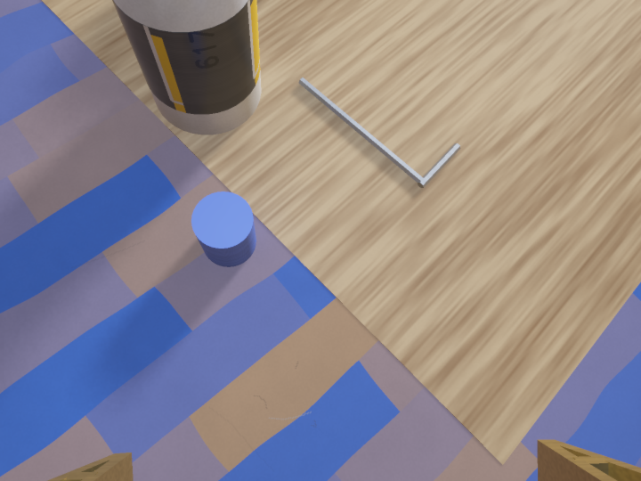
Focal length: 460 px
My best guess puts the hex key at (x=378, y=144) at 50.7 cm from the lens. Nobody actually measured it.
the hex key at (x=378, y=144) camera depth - 19.5 cm
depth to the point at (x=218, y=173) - 18.8 cm
